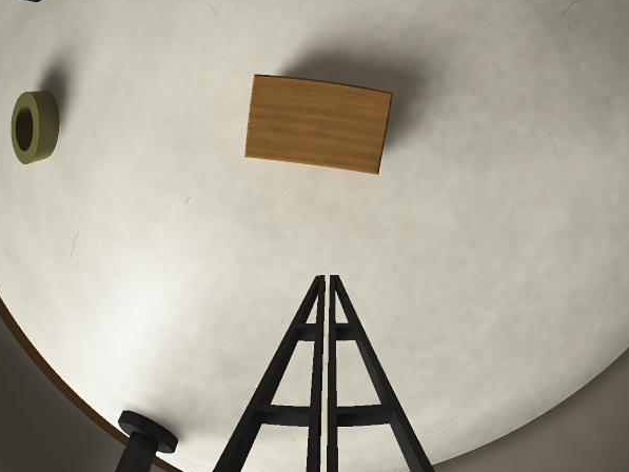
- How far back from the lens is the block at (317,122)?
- 9.6 centimetres
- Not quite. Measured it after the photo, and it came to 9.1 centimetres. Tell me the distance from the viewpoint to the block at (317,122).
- 9.1 centimetres
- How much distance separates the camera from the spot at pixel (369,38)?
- 9.7 centimetres
